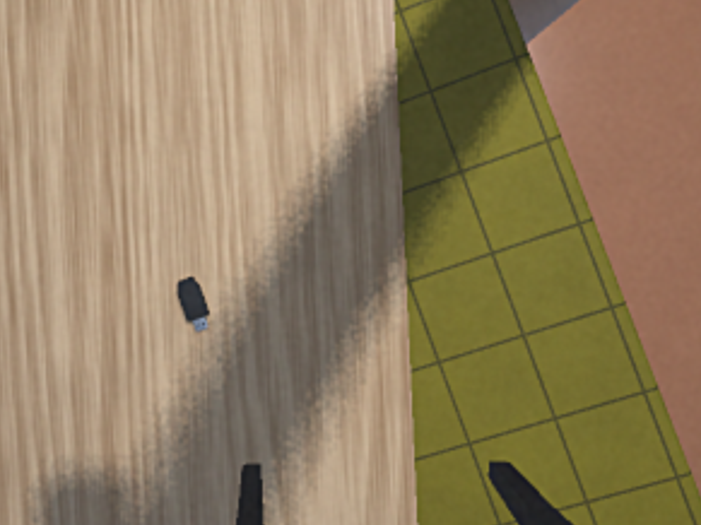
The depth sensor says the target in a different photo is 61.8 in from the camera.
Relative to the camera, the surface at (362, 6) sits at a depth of 14.2 in.
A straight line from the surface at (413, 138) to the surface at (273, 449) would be 7.6 in long.
